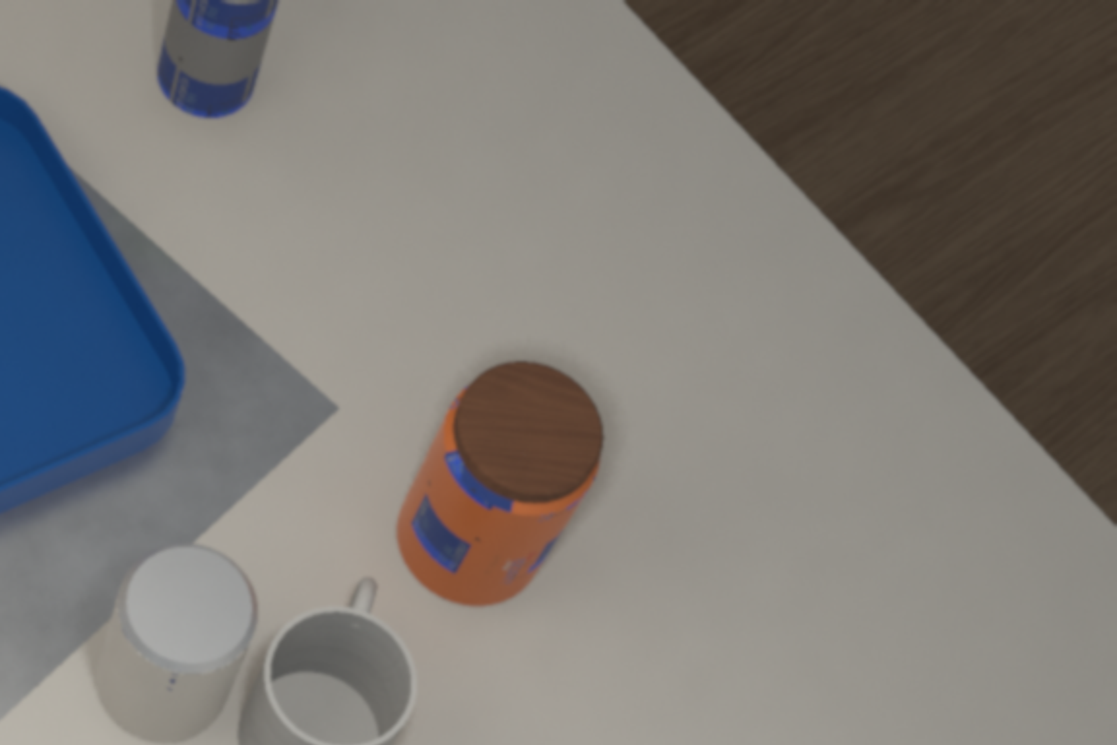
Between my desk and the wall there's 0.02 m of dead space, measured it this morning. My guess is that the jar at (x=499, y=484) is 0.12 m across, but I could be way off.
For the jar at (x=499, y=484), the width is 0.08 m.
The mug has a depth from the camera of 1.48 m.
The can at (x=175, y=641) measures 0.07 m across.
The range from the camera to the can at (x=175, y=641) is 1.37 m.
